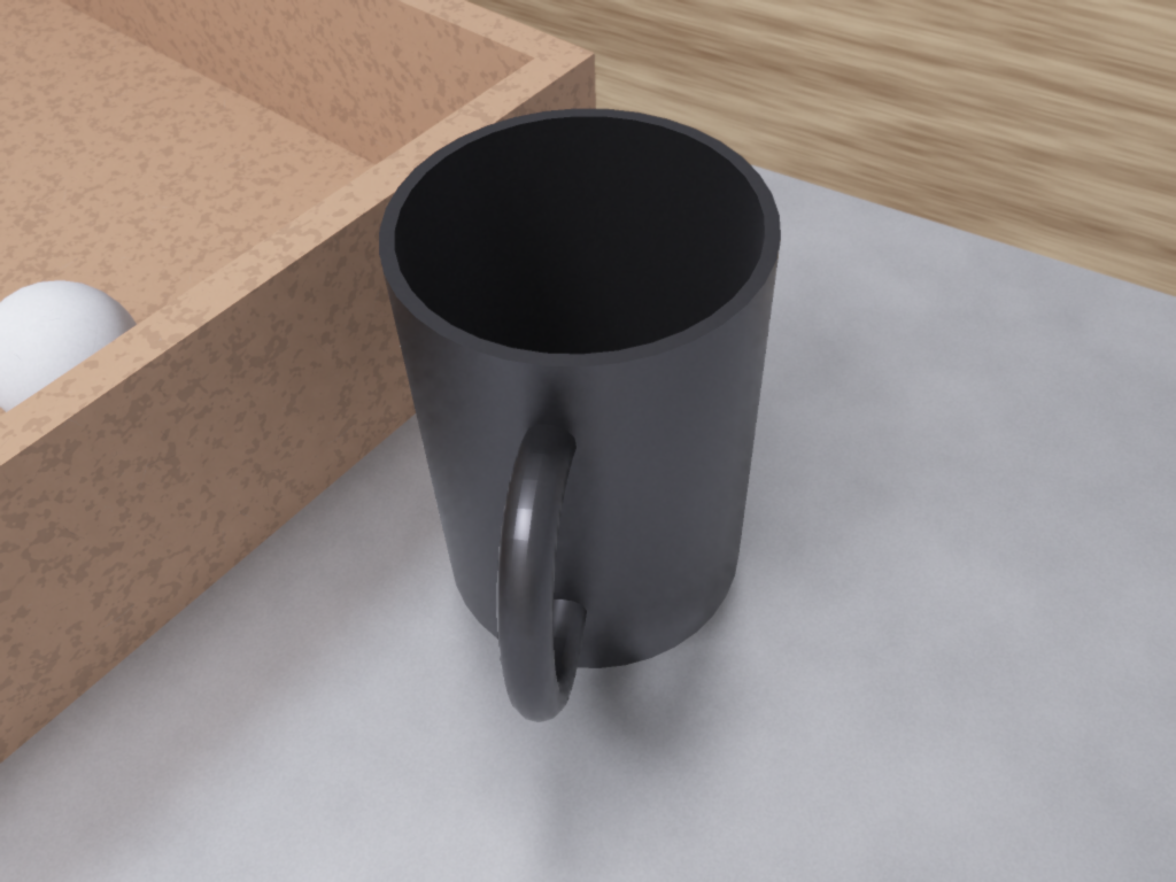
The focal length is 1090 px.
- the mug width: 7.2 cm
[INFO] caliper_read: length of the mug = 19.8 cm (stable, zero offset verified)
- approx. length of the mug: 19.8 cm
